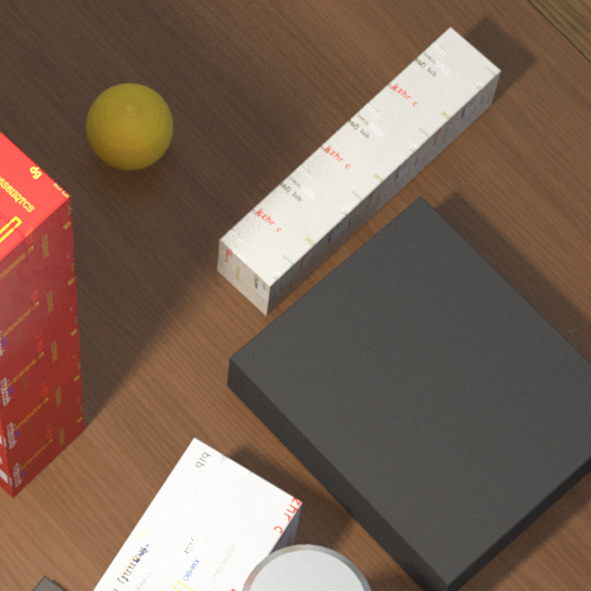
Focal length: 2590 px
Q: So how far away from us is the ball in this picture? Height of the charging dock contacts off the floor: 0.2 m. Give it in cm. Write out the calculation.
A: True size ≈ 4.8 cm
Endpoints: (86, 127), (172, 127)
Apparent size = 172 − 86 = 86 px
Distance from the camera = focal length × true size ÷ apparent size = 2590 × 4.8 ÷ 86 = 144.6 cm
